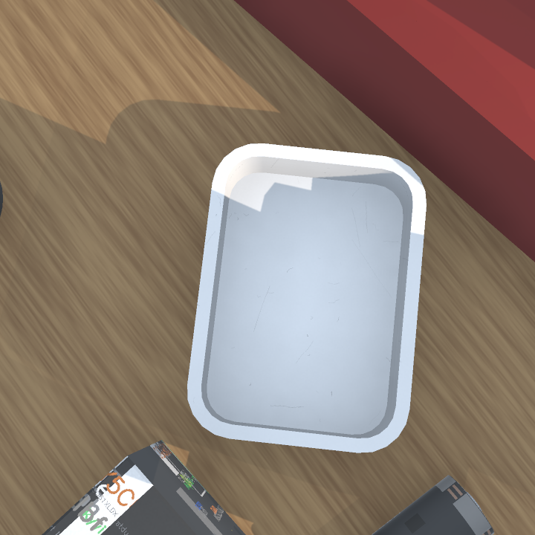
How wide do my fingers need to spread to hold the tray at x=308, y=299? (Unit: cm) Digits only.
8.1
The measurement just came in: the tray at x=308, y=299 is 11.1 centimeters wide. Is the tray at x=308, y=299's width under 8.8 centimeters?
No
